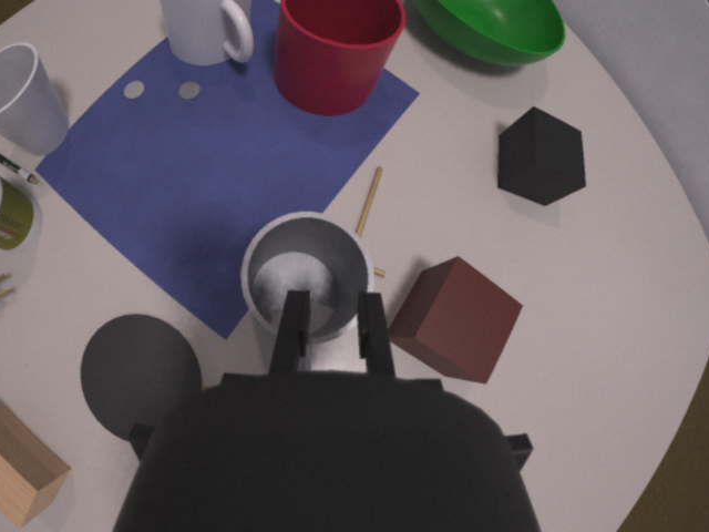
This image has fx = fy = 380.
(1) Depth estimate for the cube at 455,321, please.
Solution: Depth: 0.231 metres.
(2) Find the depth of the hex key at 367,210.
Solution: Roughly 0.29 metres.
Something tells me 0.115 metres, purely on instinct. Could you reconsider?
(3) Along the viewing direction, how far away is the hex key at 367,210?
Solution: The depth is 0.29 metres.
